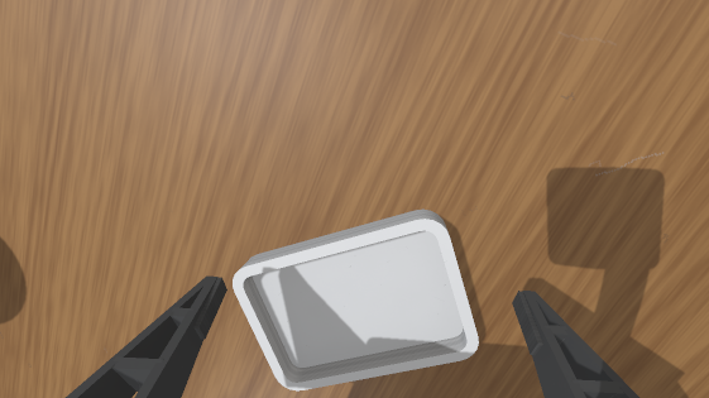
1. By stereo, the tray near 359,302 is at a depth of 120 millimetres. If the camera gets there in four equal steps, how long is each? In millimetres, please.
That would be 30 mm.
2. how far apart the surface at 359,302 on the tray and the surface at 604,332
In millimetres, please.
Measured in 3D, the distance from the surface at 359,302 on the tray to the surface at 604,332 is 89 mm.
